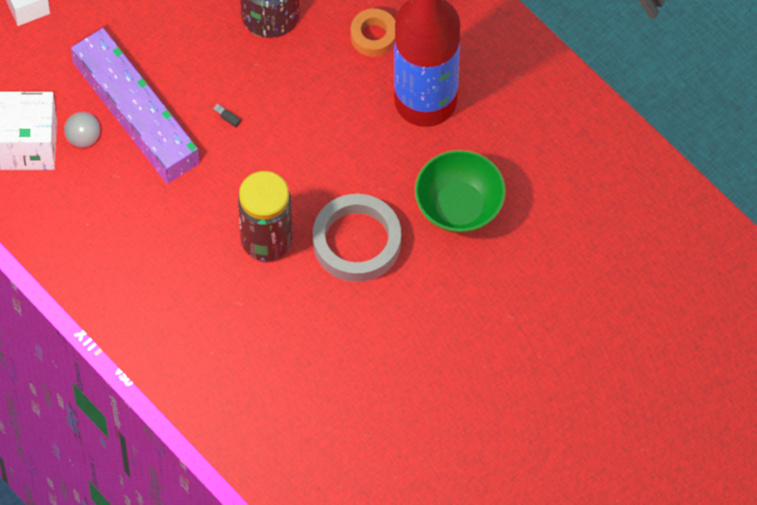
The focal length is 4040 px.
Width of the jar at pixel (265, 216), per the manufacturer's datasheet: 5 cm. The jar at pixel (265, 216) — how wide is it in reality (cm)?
5 cm
